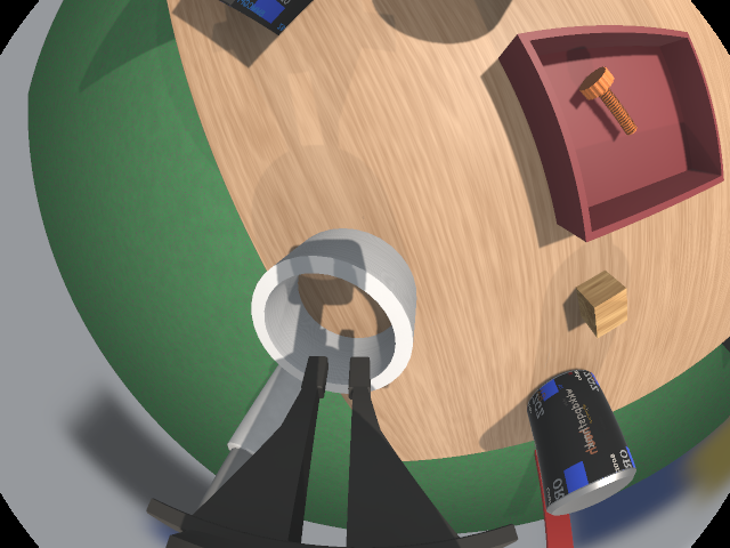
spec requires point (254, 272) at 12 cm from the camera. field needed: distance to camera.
100.3 cm.
